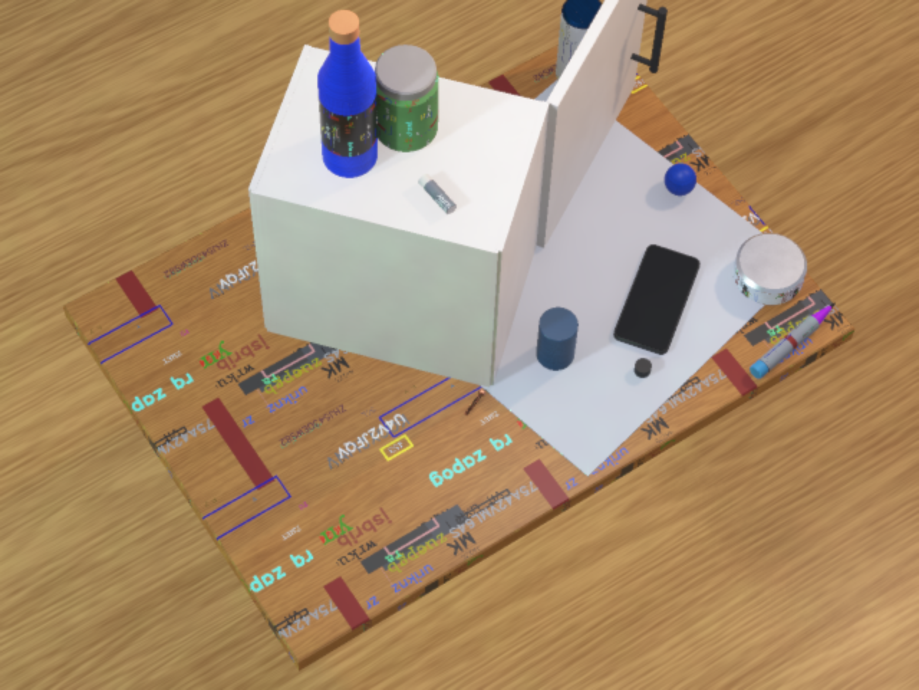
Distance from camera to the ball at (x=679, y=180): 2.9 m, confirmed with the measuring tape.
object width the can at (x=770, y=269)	0.1 m
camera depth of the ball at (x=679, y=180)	2.9 m
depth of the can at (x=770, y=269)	2.8 m
